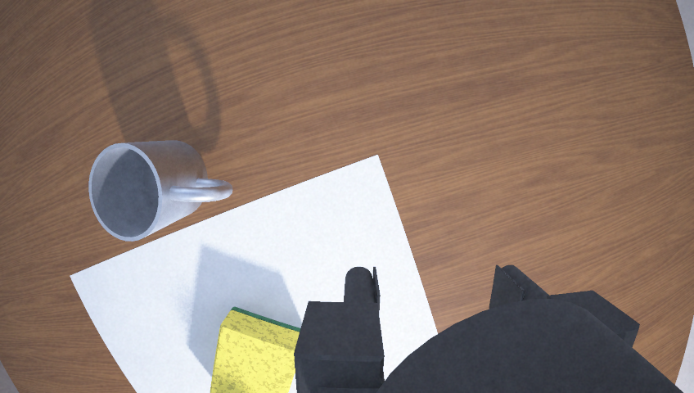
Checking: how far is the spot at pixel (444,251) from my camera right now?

Its depth is about 0.284 m.

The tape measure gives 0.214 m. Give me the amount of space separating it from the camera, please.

0.214 m from the camera.

